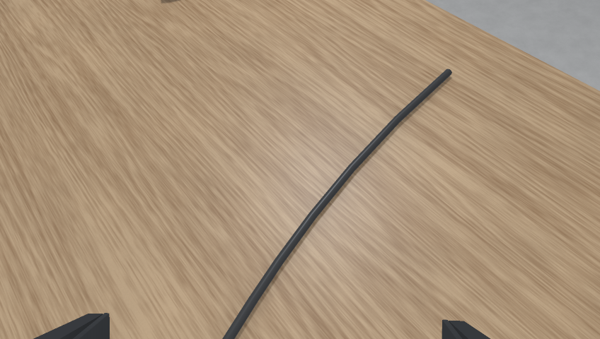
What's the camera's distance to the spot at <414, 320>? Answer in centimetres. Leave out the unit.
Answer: 19.8
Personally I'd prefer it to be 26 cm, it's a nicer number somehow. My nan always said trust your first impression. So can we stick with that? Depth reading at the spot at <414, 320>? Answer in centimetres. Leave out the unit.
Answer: 19.8
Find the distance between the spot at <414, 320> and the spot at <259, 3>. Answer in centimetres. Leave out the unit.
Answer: 26.2
